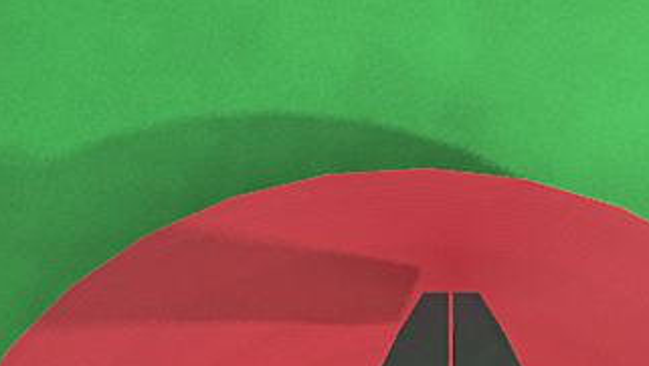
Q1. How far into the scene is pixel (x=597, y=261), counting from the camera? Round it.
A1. That's 14 centimeters.

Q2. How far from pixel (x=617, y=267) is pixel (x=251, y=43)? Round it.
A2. I'd say 9 centimeters.

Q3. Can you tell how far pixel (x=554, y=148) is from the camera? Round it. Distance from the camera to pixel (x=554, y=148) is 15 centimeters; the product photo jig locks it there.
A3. Depth: 15 centimeters.

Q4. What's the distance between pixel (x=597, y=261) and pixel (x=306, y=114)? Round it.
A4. I get 7 centimeters.

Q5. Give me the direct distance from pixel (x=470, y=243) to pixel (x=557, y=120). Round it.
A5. Straight line: 4 centimeters.

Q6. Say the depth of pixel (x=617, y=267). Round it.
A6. 14 centimeters from the camera.

